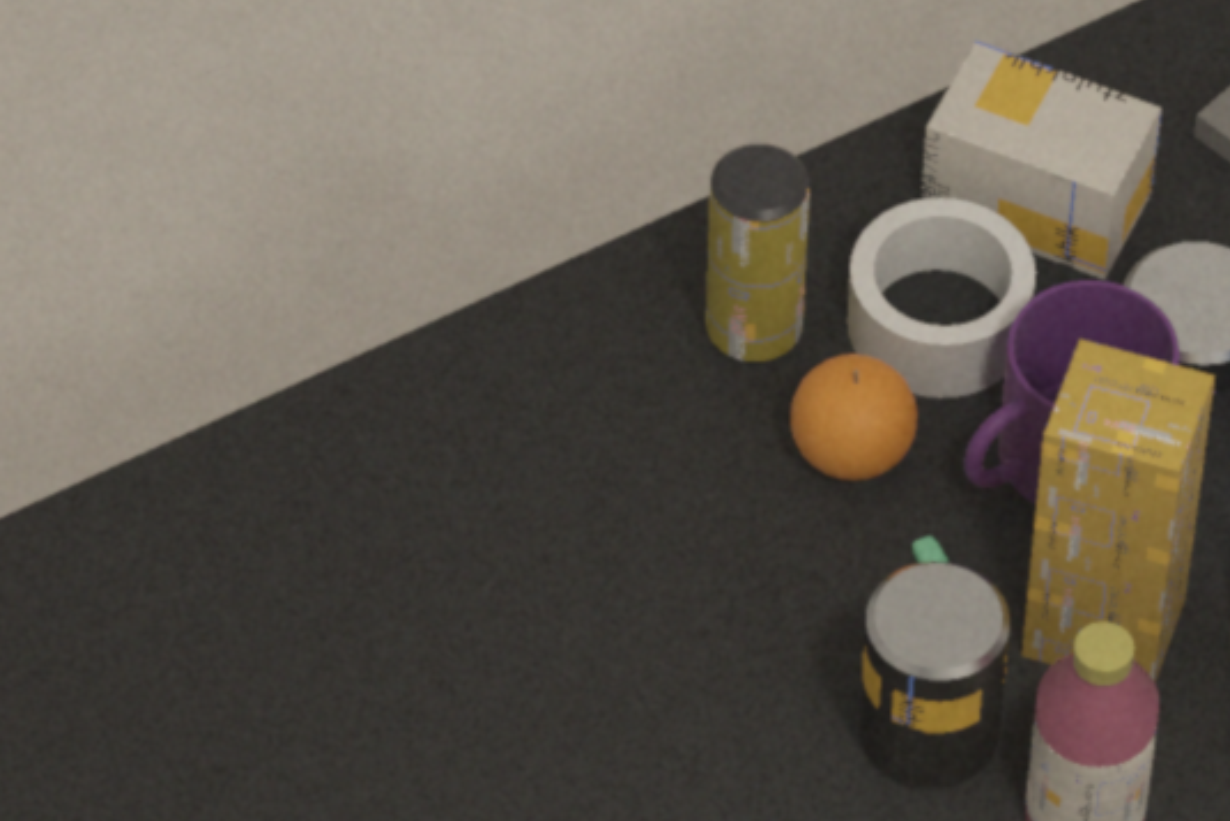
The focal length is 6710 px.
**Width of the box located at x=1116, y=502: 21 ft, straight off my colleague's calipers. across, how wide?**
I think there's been a mix-up: it looks like 0.3 ft, not 21 ft.

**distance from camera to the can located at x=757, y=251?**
~11.8 ft.

